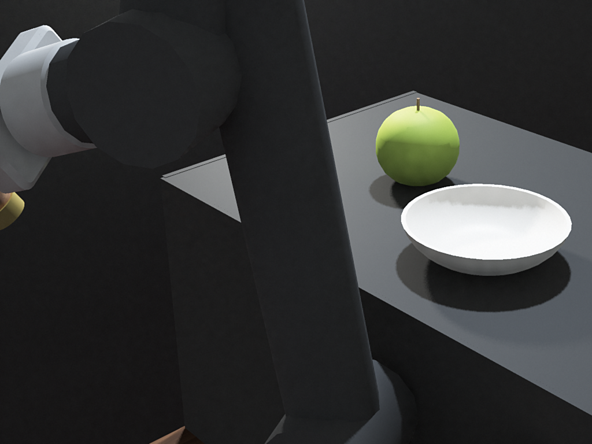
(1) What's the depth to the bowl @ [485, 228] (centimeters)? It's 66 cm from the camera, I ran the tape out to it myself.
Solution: 66
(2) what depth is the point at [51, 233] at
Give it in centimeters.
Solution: 89.9
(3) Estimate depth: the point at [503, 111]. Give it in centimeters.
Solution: 123.5
